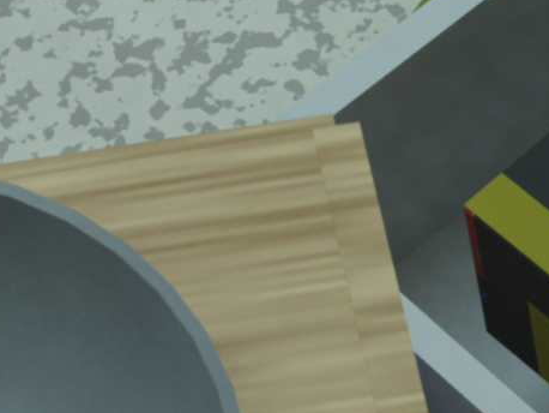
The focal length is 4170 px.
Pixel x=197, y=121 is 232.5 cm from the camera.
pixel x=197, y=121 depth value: 232.5 cm
